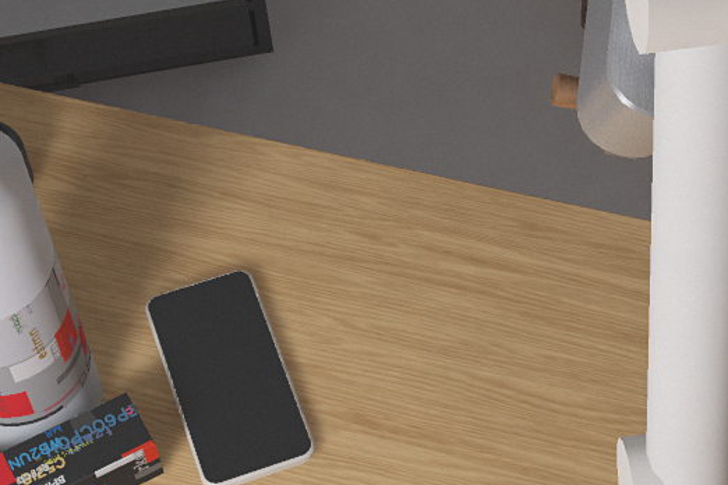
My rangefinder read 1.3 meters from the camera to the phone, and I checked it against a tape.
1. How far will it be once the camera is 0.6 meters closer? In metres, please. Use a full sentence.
That comes to 0.7 meters.
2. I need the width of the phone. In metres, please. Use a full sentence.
Measured across, the phone comes to 0.08 meters.
